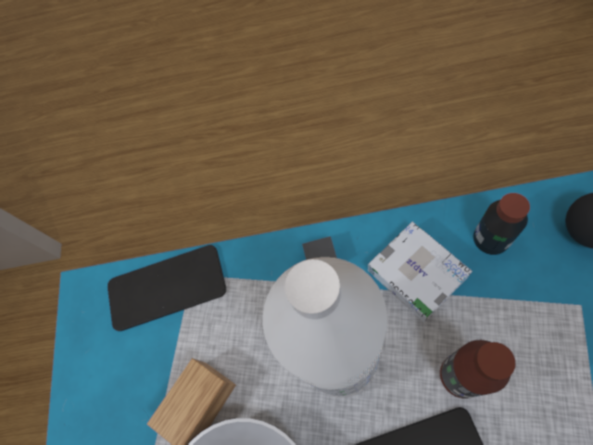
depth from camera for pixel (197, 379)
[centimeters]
48.7 cm

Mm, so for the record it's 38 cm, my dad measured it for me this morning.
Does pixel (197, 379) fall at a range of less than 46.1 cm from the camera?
Yep

